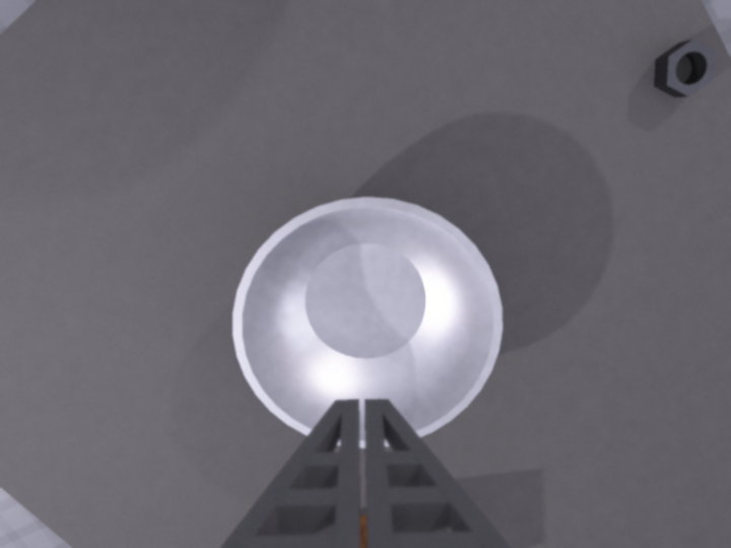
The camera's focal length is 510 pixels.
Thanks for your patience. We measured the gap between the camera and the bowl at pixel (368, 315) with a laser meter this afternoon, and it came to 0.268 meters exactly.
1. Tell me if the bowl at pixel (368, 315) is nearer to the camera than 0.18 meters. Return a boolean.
false
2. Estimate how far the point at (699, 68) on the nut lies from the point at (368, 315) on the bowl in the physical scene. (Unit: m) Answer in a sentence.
I get 0.195 meters.
